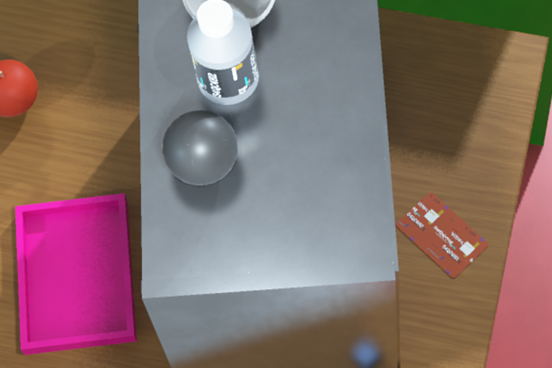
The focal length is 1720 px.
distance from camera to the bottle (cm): 147
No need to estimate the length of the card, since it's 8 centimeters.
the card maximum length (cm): 8
